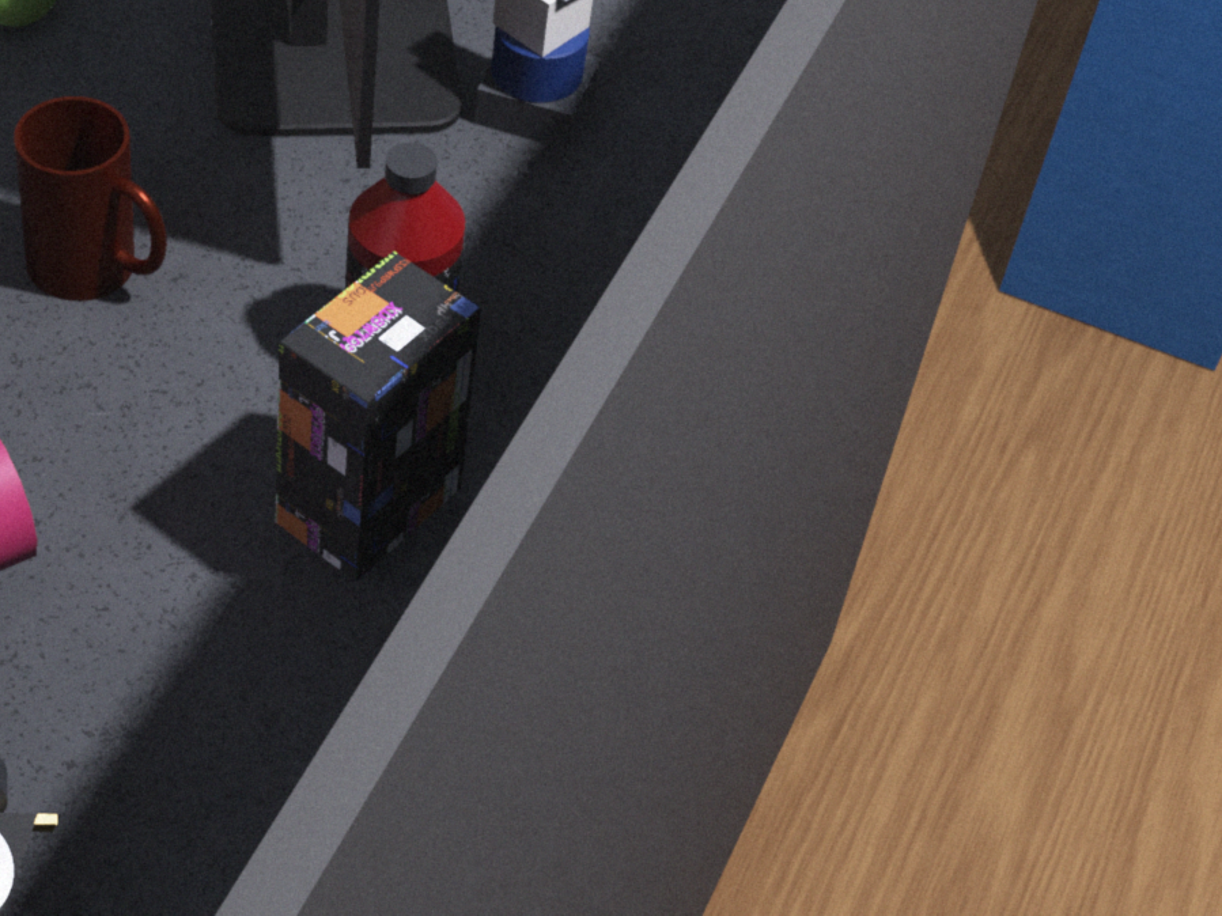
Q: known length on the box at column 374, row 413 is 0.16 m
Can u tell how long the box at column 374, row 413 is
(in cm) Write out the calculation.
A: Real size = 16.0 cm (as stated)
There's nothing to calculate: the length is 16.0 cm.
